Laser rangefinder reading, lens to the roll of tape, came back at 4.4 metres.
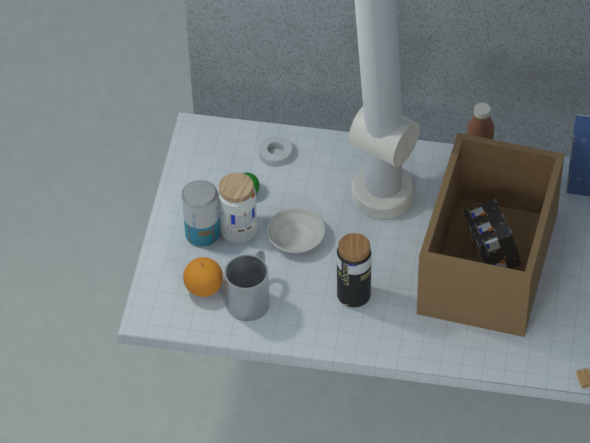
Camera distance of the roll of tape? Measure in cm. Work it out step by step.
Depth ≈ 440.0 cm (your figure)
Answer: 440.0 cm
